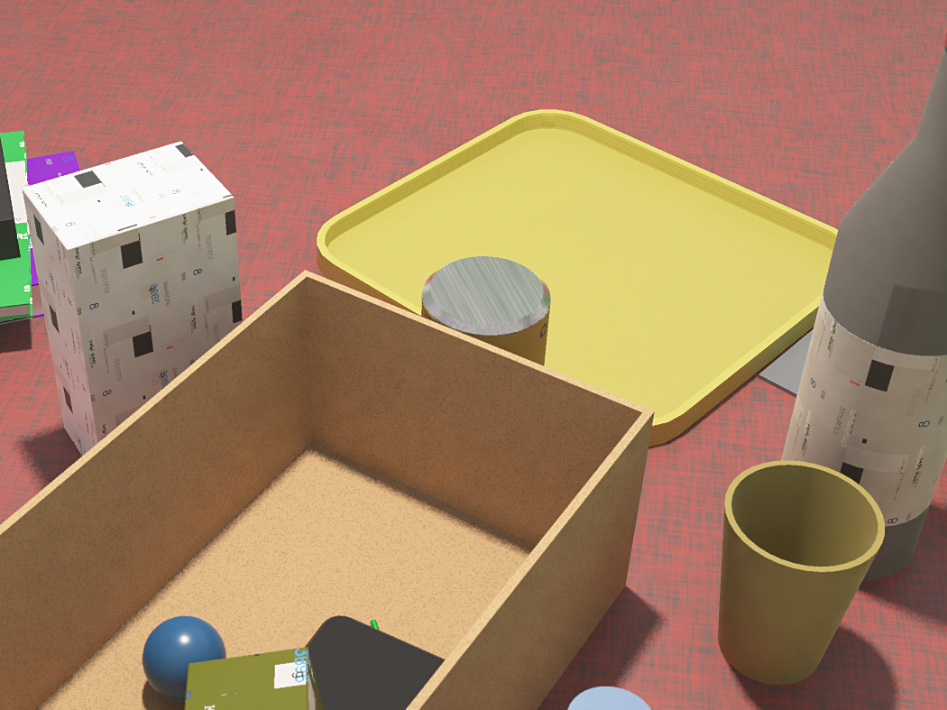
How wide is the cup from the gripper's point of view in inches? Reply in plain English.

The width across the cup works out to 2.5 in.

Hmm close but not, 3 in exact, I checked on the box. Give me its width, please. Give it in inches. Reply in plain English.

The width of the cup is 3 in.

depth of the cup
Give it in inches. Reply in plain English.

The cup has a depth from the camera of 31.1 in.

